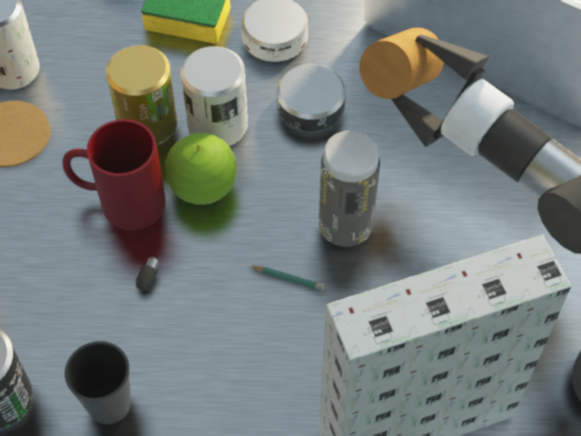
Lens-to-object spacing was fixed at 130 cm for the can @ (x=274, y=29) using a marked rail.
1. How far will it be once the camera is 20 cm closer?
110 cm
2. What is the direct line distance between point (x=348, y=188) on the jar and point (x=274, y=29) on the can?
Around 29.7 cm
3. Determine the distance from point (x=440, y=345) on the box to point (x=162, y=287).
Around 38.9 cm
